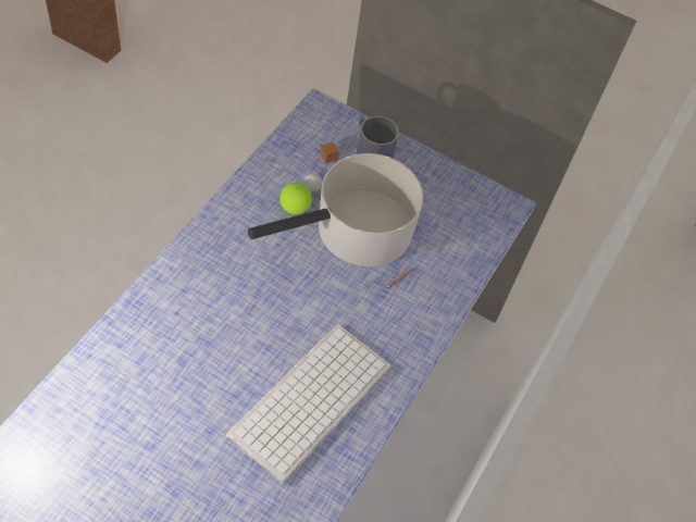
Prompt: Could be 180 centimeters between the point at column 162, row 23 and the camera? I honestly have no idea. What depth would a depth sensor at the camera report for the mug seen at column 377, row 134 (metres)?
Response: 1.97

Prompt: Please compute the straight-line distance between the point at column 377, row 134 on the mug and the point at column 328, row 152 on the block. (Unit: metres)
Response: 0.12

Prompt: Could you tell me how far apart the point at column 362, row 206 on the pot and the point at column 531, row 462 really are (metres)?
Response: 1

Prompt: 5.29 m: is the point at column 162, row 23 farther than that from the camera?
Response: No.

